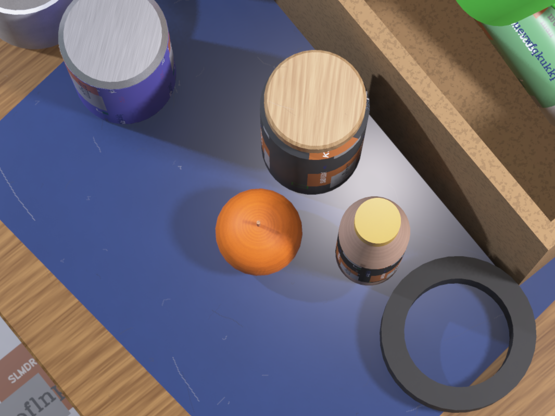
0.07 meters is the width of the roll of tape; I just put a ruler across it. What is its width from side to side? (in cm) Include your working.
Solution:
Real size ≈ 7.0 cm (given)
Answer: 7.0 cm
